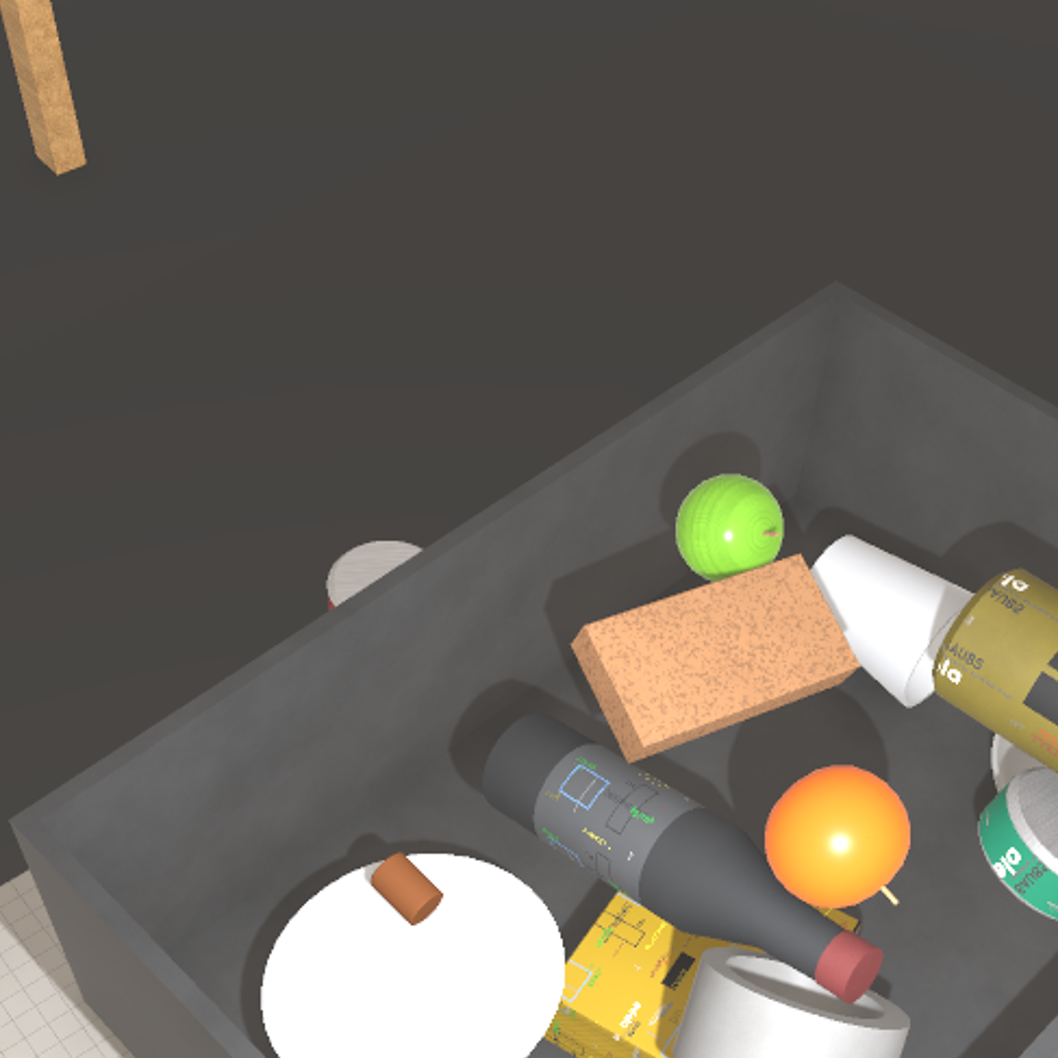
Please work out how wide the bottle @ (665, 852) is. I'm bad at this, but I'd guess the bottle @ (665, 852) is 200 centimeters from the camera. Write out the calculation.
Distance ≈ 78.2 cm
Edges: (651, 912), (714, 816)
Size in pixels = √((714 - 651)² + (912 - 816)²) = 115 px
Focal length ≈ 1570 px
Real size = distance · size in pixels / focal length = 78.2 · 115 / 1570 = 5.7 cm
